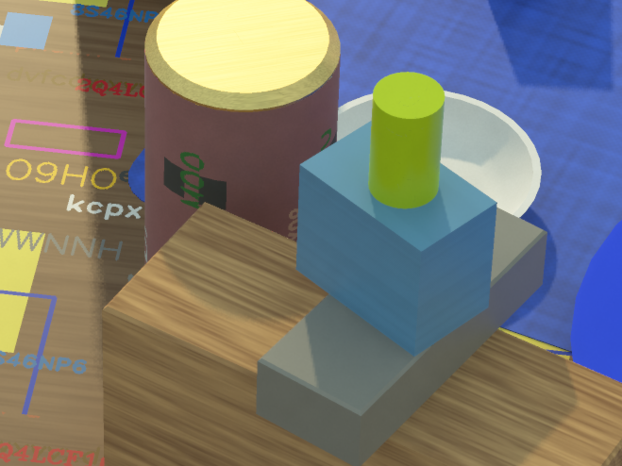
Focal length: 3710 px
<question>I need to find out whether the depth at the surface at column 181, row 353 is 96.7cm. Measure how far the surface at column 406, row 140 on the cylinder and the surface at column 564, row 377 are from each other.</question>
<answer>Roughly 11.2cm</answer>
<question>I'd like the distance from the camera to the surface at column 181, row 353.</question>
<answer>Roughly 119.2cm</answer>
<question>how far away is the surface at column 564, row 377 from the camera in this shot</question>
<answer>Roughly 118.2cm</answer>
